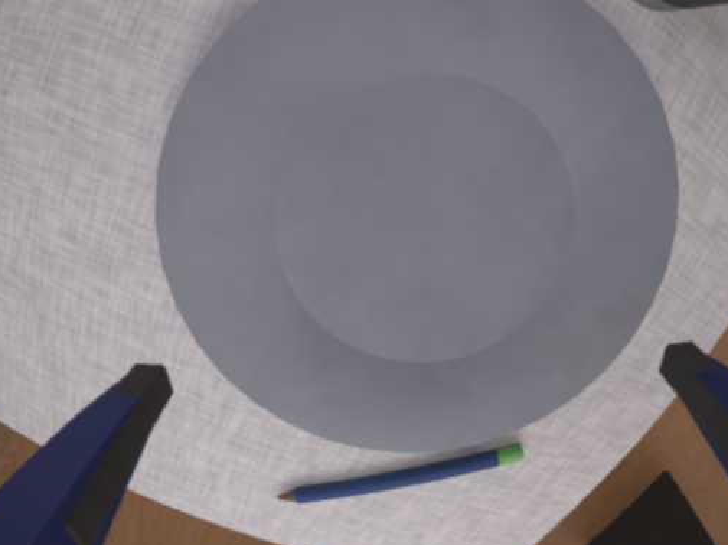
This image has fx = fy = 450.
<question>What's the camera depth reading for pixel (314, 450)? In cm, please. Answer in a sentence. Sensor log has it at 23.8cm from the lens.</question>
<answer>The distance between the lens and pixel (314, 450) is 23.8 centimeters.</answer>
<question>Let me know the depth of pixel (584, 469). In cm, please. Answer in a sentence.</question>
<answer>The distance between the lens and pixel (584, 469) is 25 centimeters.</answer>
